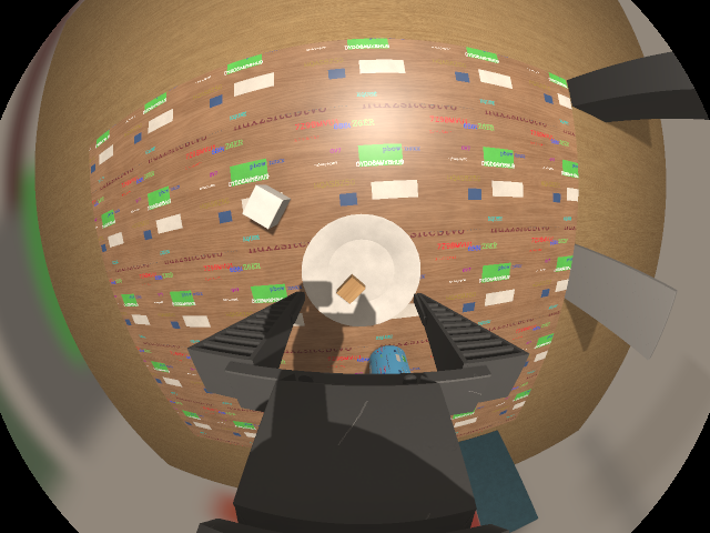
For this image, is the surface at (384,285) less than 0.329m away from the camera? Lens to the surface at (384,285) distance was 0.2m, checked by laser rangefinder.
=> Yes
